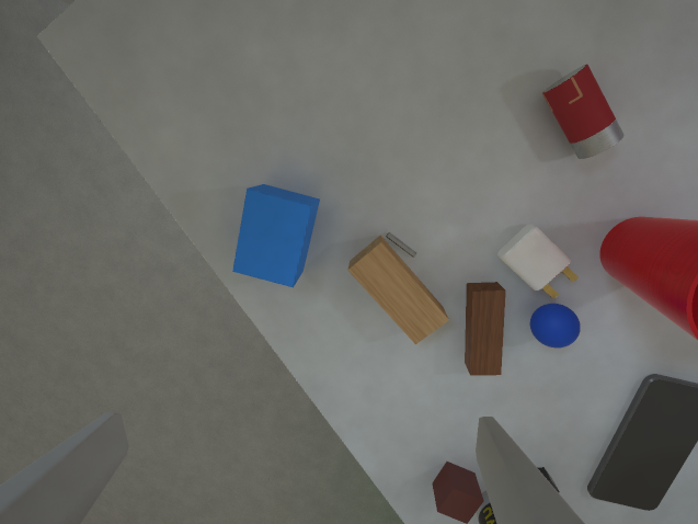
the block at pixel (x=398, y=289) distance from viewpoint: 321 mm
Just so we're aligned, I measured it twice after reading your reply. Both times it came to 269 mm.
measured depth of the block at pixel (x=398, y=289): 269 mm
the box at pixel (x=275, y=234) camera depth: 248 mm
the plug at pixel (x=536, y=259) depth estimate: 268 mm
